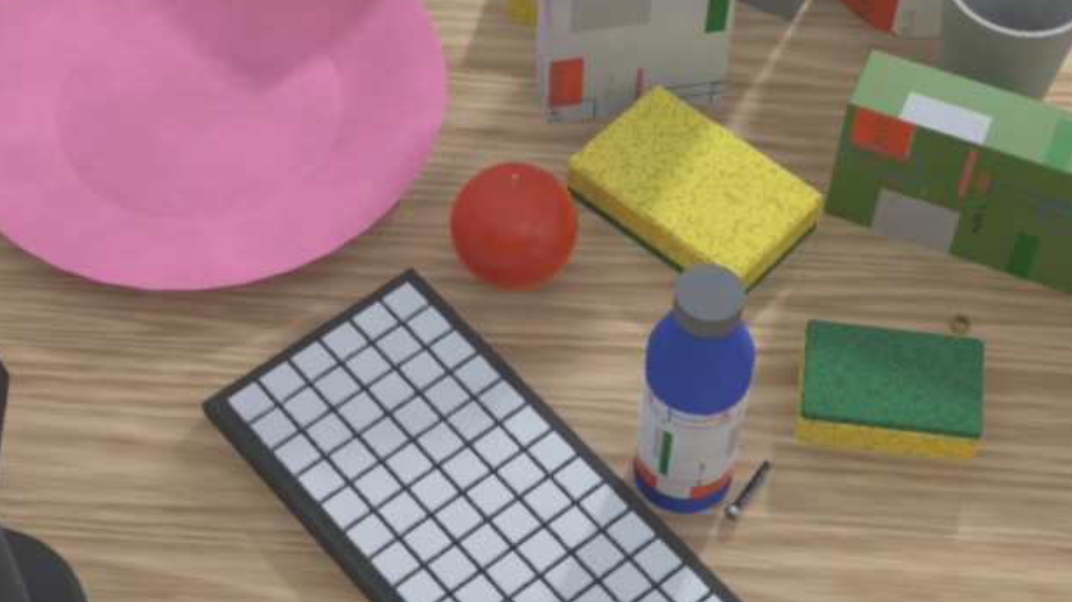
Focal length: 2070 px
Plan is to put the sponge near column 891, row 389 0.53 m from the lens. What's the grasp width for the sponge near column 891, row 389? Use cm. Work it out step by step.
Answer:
Depth: about 100.5 cm
Edge pixels: (885, 449), (898, 331)
Size in pixels = sqrt((898 - 885)^2 + (449 - 331)^2) = 119 px
Physical size = depth * size in pixels / focal length = 100.5 * 119 / 2070 = 5.8 cm
